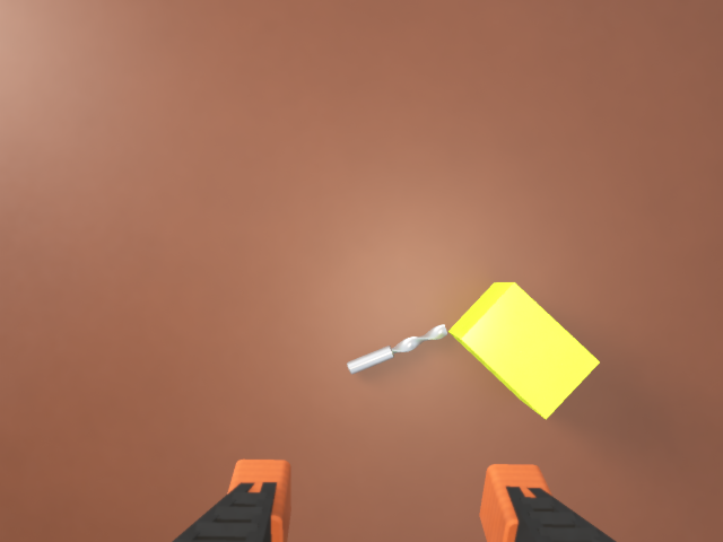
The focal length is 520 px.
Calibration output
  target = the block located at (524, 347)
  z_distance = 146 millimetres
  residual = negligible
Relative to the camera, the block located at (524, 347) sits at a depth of 146 millimetres.
